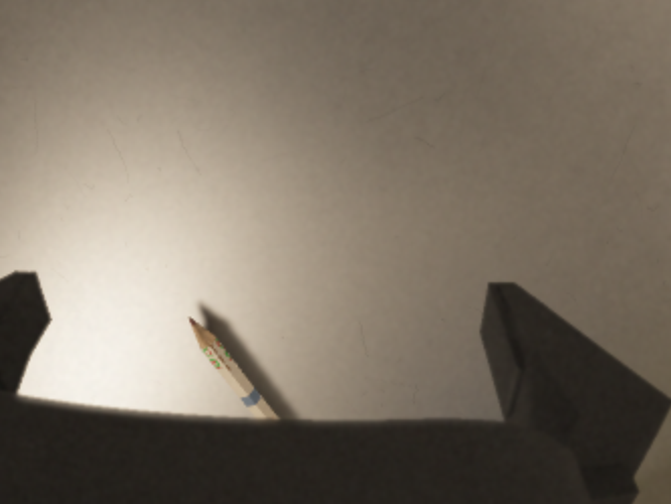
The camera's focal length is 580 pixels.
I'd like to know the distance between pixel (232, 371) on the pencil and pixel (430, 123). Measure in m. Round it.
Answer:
0.11 m
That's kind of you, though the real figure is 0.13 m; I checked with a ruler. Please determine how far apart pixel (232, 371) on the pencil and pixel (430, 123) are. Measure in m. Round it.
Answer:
0.13 m
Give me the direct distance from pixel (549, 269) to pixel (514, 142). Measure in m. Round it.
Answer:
0.06 m
